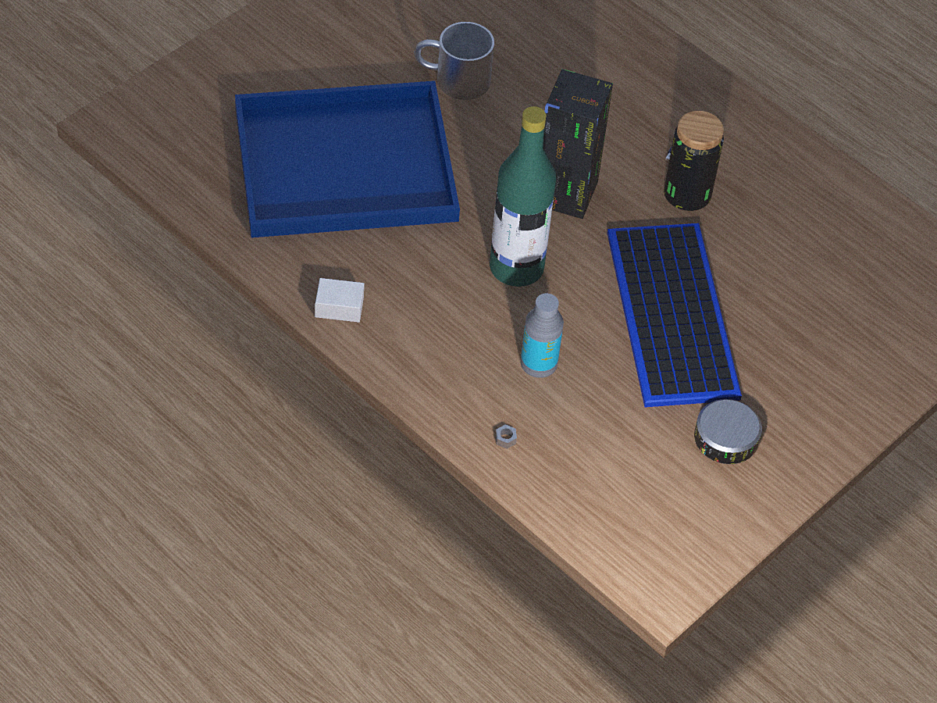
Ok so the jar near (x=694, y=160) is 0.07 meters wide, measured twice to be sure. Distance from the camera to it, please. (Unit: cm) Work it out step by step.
Real size = 7.0 cm (given)
Edge pixels: (670, 155), (717, 165)
Apparent size = sqrt((717 - 670)**2 + (165 - 155)**2) = 48 px
Focal length ~ 2280 px
Depth = focal length * real size / apparent size = 2280 * 7.0 / 48 = 332.5 cm
